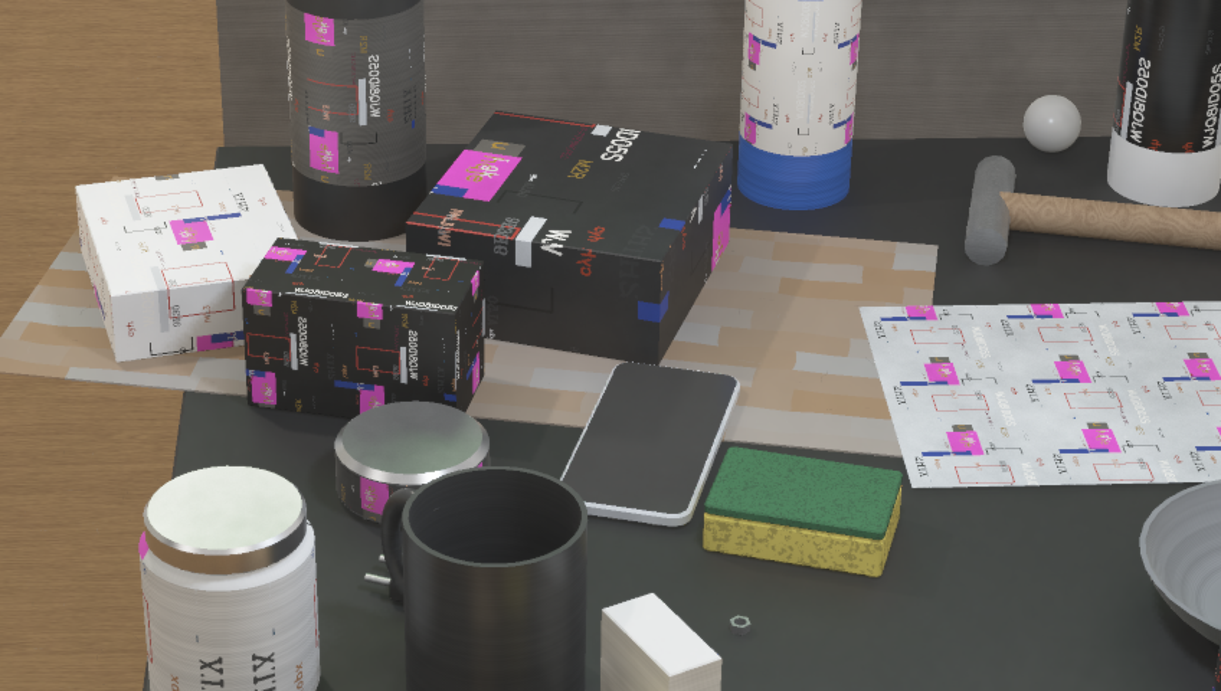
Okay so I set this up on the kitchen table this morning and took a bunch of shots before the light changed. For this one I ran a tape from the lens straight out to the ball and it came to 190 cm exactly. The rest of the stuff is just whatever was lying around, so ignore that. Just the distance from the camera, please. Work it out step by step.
Depth = 190.0 cm (from the question)
No estimate is needed, so the answer is 190.0 cm.
